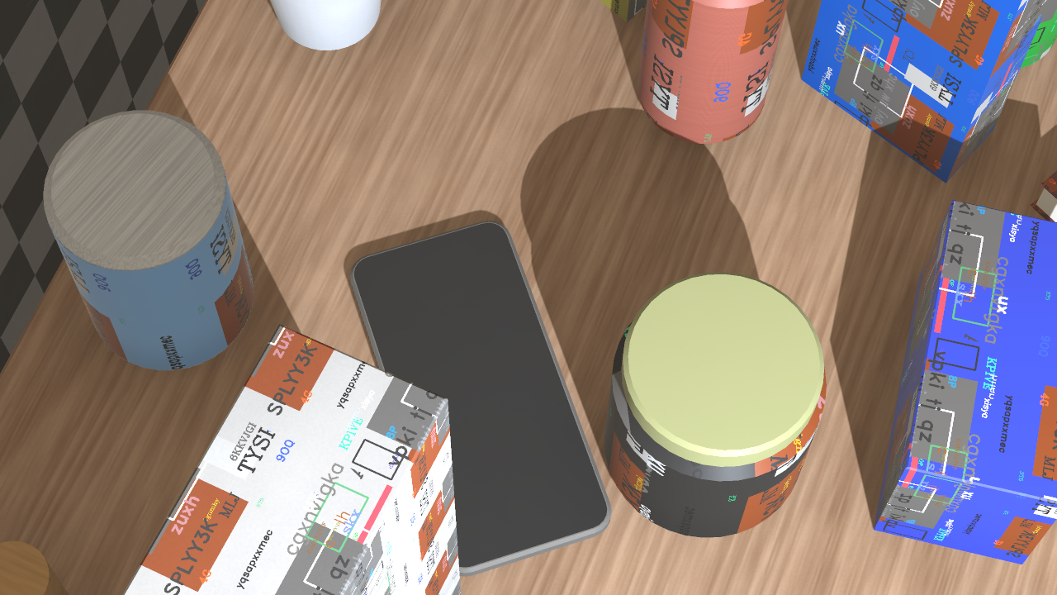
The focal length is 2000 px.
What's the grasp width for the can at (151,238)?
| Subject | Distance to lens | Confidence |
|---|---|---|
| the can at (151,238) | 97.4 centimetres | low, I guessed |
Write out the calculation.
Depth ~ 82.3 cm
Opposite edges: (68, 268), (234, 212)
Size in pixels = sqrt((234 - 68)**2 + (268 - 212)**2) = 175 px
Actual size = depth * size in pixels / focal length = 82.3 * 175 / 2000 = 7.2 cm
